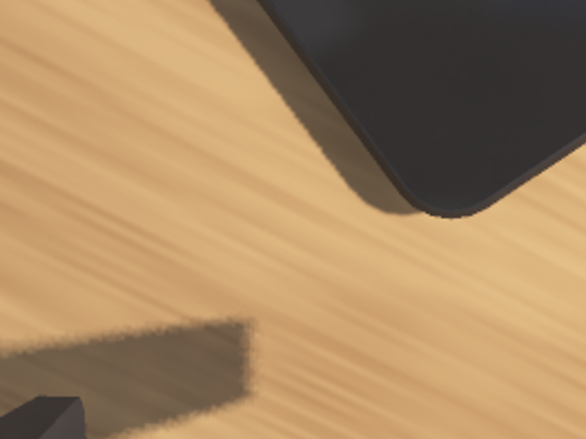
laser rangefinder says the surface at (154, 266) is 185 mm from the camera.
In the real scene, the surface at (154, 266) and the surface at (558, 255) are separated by 84 mm, point to point.
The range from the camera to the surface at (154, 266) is 185 mm.
